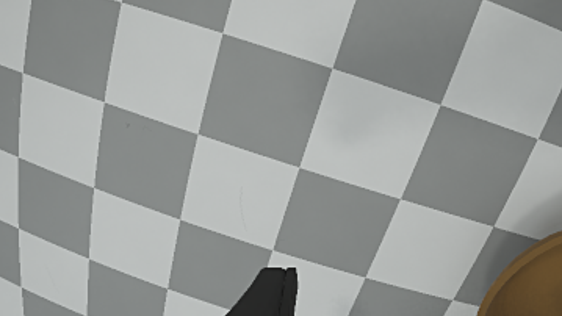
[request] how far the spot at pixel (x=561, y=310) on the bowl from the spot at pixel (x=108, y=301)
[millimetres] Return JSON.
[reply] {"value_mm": 189}
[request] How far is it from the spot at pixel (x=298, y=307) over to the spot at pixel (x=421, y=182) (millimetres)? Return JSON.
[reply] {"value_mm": 72}
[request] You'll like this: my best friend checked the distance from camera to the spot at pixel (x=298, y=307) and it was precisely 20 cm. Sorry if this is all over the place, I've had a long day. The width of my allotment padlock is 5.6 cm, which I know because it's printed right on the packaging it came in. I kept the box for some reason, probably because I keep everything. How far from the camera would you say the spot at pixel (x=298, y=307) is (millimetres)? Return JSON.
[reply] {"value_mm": 200}
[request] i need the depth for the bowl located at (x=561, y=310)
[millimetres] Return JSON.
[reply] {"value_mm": 179}
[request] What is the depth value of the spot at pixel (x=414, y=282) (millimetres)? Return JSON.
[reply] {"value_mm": 187}
